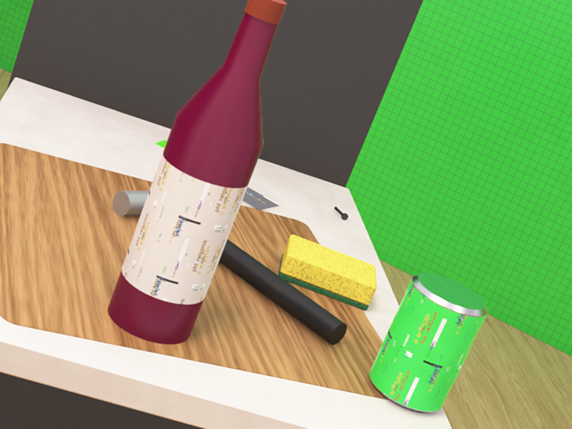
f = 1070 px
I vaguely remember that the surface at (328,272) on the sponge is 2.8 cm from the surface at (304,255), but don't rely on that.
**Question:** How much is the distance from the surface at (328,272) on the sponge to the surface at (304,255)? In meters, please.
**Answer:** 0.032m

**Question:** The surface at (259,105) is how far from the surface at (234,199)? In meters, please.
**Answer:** 0.079m

